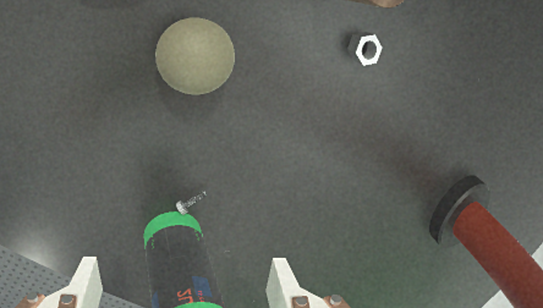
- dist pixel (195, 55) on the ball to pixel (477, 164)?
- 34.1 cm
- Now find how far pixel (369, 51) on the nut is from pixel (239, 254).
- 18.6 cm
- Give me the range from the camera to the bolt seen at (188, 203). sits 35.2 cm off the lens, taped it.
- 35.2 cm
